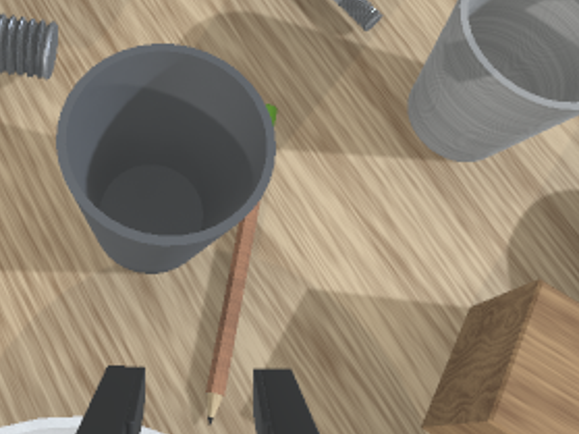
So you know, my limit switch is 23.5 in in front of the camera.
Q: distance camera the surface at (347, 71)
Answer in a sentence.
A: The surface at (347, 71) has a depth from the camera of 13.4 in.
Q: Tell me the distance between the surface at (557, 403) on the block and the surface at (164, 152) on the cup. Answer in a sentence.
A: In the real scene, the surface at (557, 403) on the block and the surface at (164, 152) on the cup are separated by 6.6 in, point to point.
